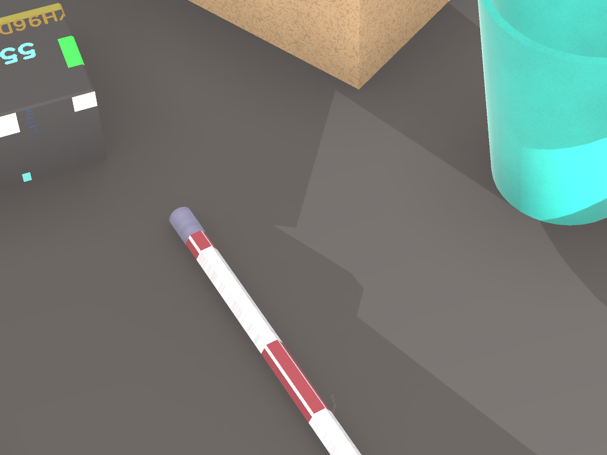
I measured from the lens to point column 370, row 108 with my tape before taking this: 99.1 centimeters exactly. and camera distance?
99.1 centimeters
